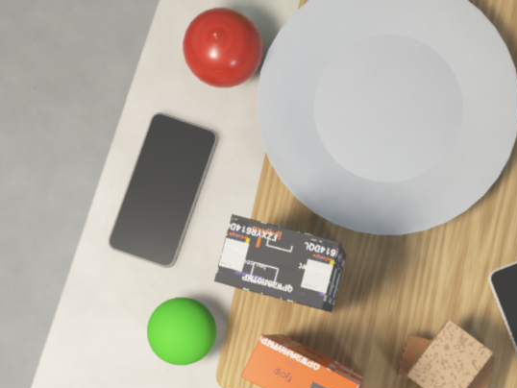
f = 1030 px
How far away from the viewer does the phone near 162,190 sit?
around 103.1 cm
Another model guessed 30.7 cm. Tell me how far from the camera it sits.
around 103.1 cm
